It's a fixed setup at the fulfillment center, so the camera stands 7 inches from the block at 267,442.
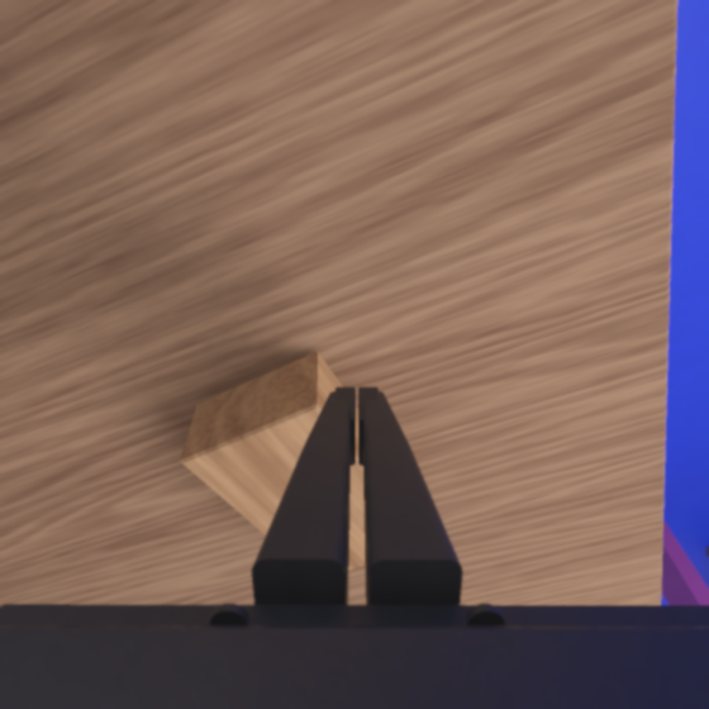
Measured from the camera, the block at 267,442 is 7 inches away.
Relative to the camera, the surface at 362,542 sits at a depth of 8.8 inches.
